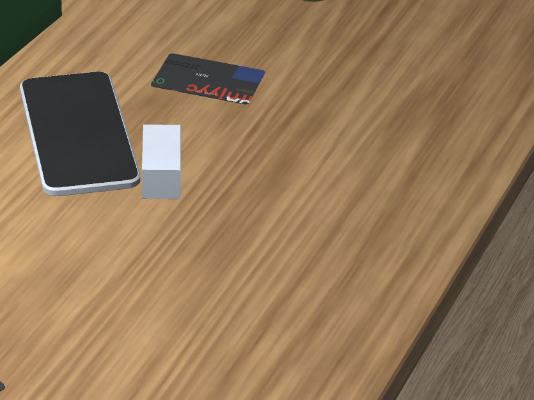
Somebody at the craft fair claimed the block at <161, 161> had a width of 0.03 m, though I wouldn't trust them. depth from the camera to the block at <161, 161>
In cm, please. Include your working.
Physical span ≈ 2.9 cm
Opposite edges: (142, 161), (180, 161)
Span in pixels = 180 − 142 = 38 px
Focal length ≈ 1890 px
Depth = focal length × physical span ÷ span in pixels = 1890 × 2.9 ÷ 38 = 144.2 cm
